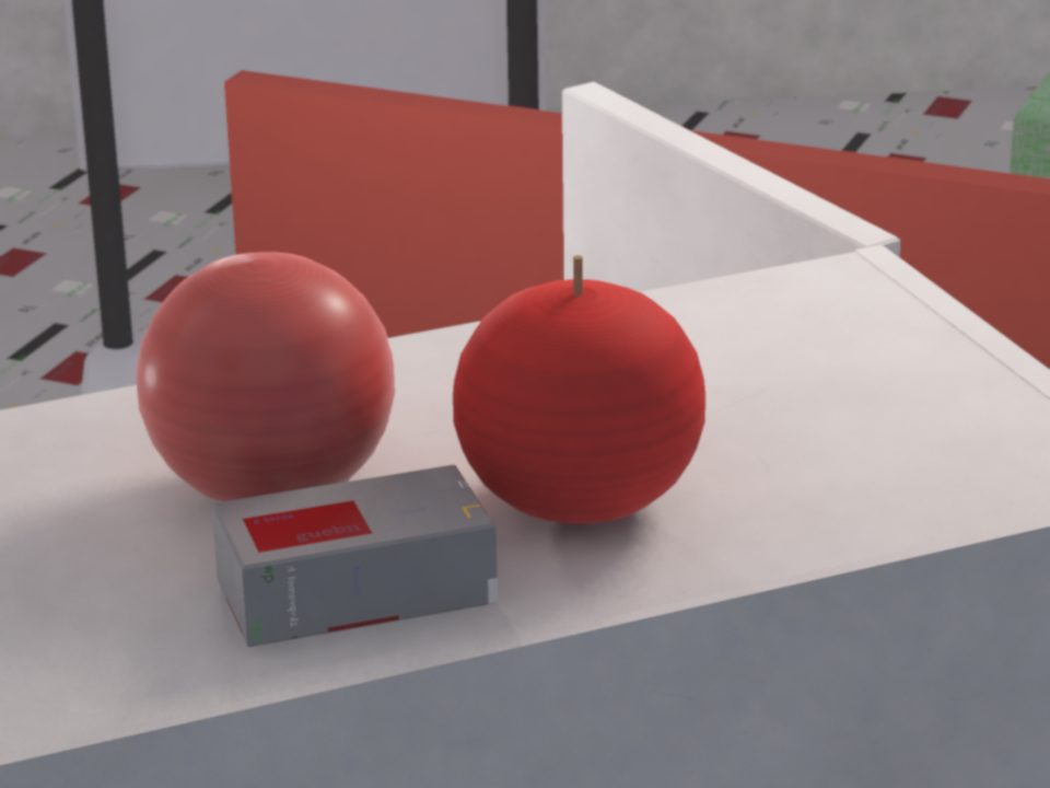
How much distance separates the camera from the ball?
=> 69.1 cm or so.
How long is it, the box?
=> I'd say 7.1 cm.
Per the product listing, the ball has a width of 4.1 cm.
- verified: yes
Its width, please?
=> 4.1 cm
